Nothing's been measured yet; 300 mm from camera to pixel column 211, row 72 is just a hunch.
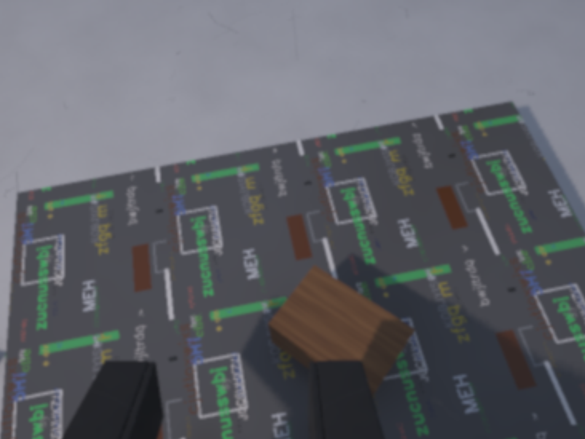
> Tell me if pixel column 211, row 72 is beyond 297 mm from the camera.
no
